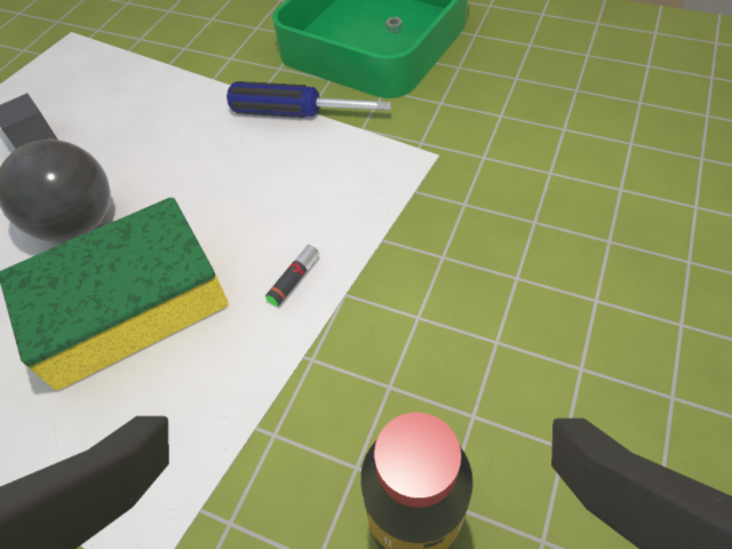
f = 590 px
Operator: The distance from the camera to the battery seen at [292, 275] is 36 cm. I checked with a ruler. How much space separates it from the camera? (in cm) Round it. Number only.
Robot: 36
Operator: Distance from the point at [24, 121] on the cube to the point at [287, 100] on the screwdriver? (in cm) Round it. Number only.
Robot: 19
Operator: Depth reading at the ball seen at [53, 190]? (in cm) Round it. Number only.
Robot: 35
